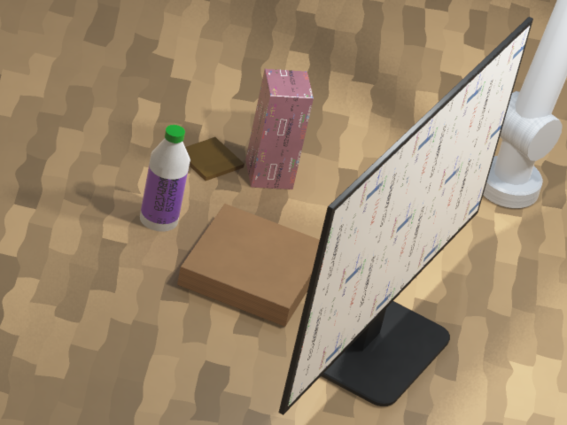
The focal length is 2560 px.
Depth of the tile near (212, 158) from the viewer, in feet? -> approximately 13.6ft
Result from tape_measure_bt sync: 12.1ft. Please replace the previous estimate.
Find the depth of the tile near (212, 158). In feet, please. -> 12.1ft
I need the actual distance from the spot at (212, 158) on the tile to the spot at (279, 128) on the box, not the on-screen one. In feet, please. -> approximately 0.4ft
